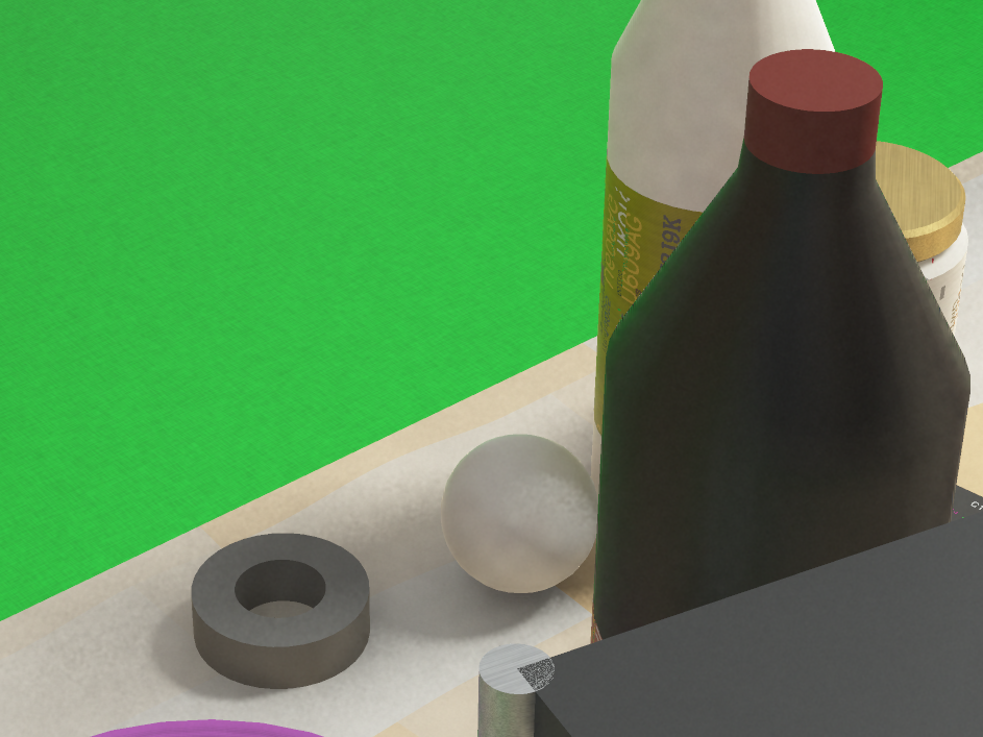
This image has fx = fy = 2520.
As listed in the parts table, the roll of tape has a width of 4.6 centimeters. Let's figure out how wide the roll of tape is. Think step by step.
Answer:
Physical size = 4.6 cm (given)
So the width is 4.6 cm.
